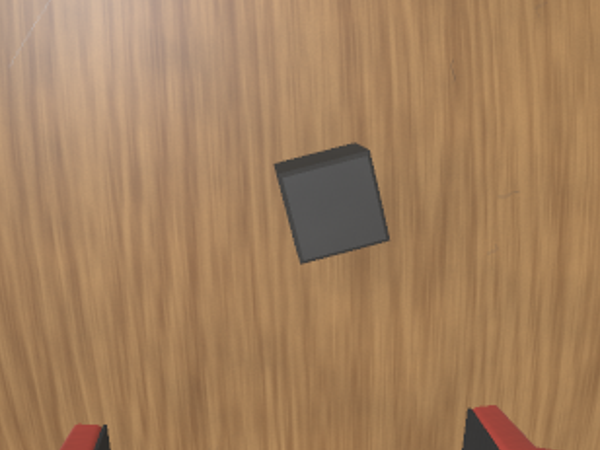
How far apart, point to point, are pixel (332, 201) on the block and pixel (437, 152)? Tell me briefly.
That's roughly 0.06 metres.

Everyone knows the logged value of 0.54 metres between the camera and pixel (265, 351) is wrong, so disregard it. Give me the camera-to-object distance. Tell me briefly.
0.25 metres, roughly.

